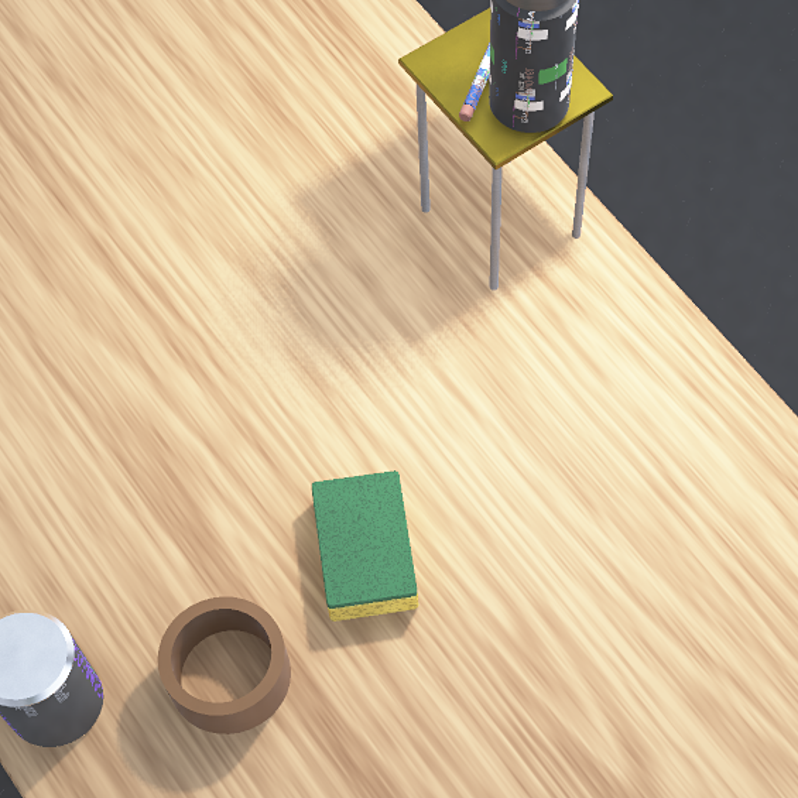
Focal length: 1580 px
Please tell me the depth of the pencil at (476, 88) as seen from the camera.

1245mm

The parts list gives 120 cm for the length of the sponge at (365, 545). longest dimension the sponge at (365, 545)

I think there's been a mix-up: it looks like 117mm, not 120 cm.

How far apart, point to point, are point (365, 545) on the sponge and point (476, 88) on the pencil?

373mm

